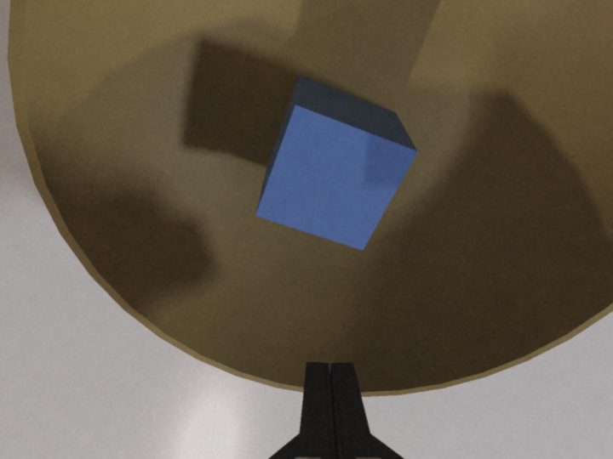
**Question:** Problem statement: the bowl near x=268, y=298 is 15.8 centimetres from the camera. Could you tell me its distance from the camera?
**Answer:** 15.8 centimetres.

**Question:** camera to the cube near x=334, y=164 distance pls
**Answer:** 11.1 centimetres.

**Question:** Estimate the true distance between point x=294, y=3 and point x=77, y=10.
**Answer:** 5.8 centimetres.

